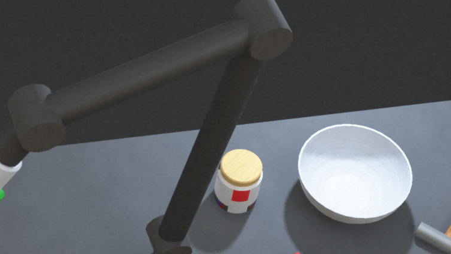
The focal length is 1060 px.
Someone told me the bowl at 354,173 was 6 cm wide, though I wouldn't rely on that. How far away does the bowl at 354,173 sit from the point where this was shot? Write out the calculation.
Physical span: about 18.8 cm
Endpoints: (298, 173), (411, 173)
Span in pixels = 411 - 298 = 113 px
Depth = focal length * physical span / span in pixels = 1060 * 18.8 / 113 = 176.4 cm
